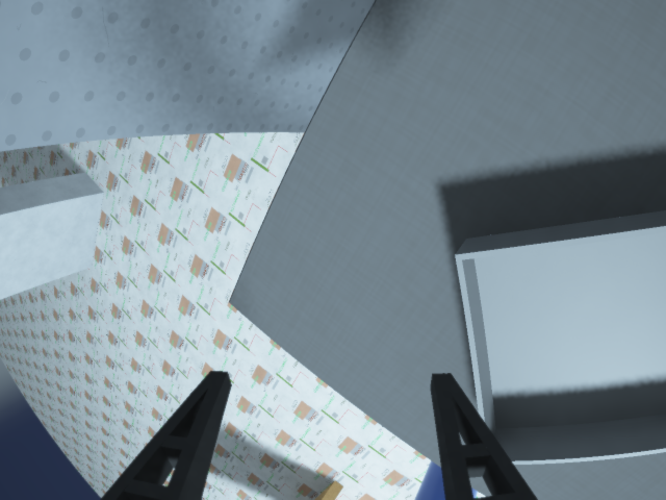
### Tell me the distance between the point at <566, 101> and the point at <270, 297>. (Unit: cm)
22.5 centimeters

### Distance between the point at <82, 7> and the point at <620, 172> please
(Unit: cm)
46 centimeters

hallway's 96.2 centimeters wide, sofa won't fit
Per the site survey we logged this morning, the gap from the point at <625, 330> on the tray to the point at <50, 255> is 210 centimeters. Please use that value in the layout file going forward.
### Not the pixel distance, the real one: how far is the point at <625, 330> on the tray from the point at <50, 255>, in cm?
210 centimeters

